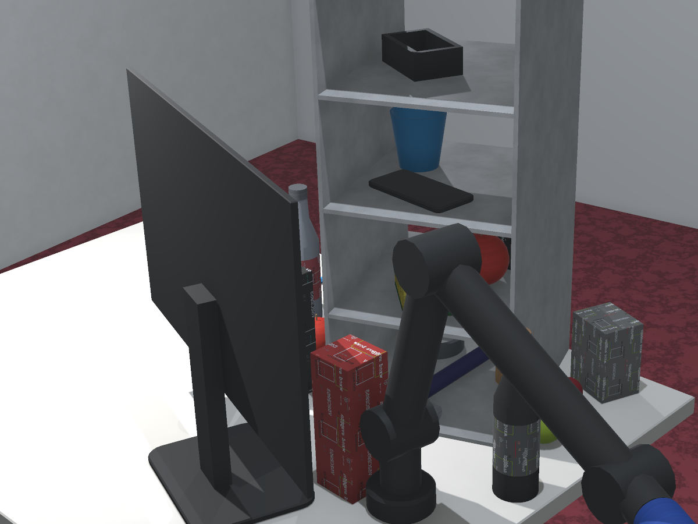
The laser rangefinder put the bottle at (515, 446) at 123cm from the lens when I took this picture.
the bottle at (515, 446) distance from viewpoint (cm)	123
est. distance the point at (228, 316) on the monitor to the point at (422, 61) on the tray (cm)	33
